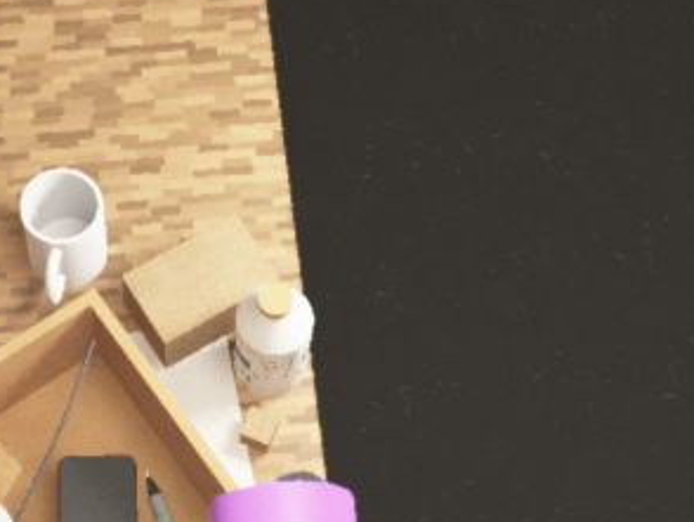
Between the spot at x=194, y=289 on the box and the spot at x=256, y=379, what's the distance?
0.1 m
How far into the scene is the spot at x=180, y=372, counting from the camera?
1.82 m
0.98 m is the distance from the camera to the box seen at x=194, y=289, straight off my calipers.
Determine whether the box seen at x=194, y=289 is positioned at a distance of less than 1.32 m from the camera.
Yes
